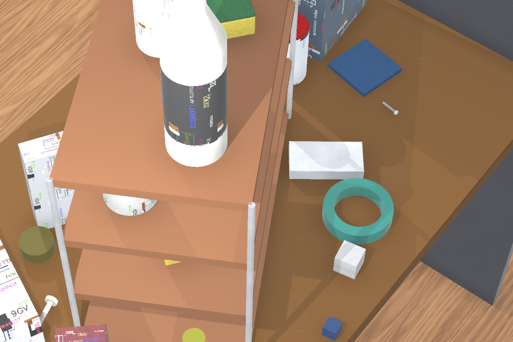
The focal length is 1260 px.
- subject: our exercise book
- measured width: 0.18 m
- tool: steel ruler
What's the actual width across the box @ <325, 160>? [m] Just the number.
0.06
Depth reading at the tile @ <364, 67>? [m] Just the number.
2.15
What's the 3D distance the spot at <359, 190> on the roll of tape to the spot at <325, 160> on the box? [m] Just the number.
0.08
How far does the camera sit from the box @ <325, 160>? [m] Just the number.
2.01
